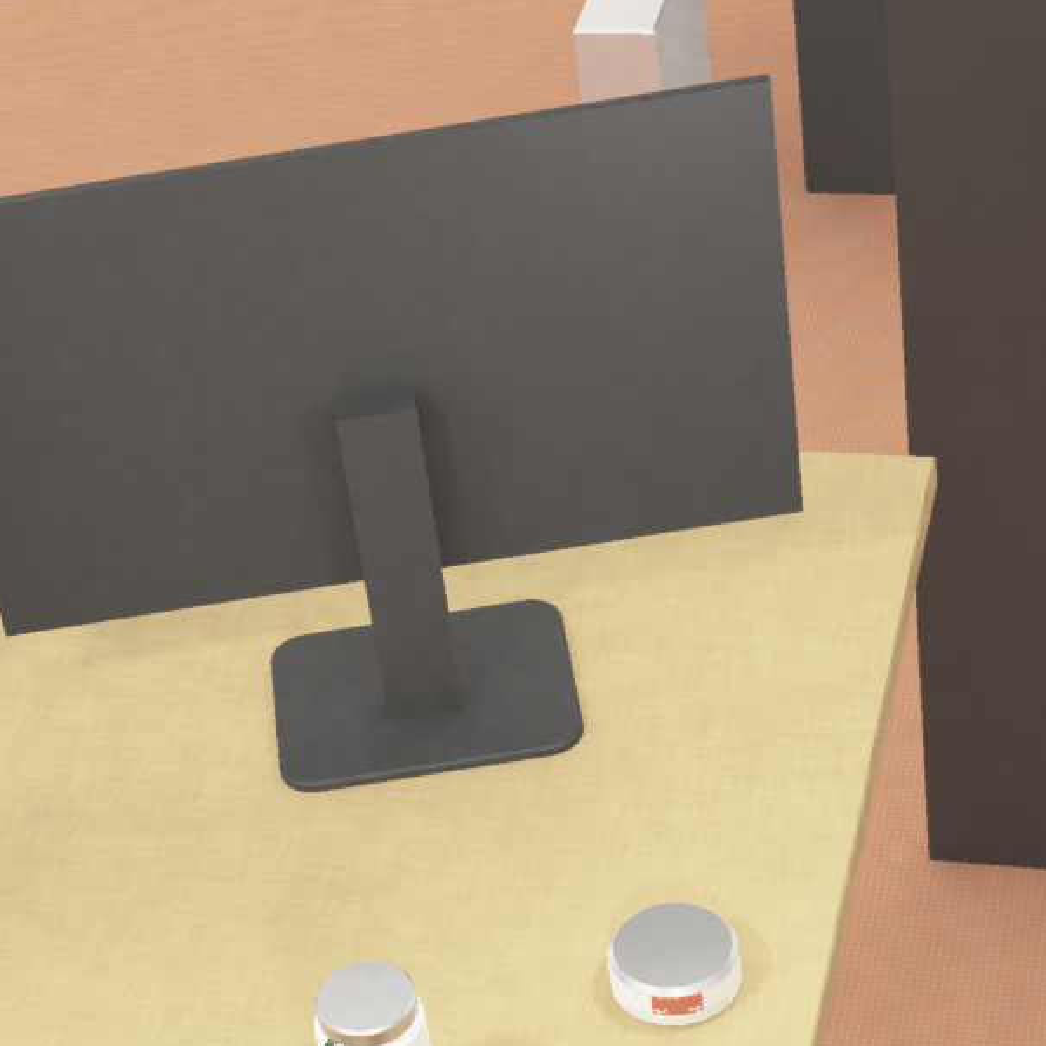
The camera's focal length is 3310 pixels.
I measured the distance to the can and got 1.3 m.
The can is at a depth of 1.3 m.
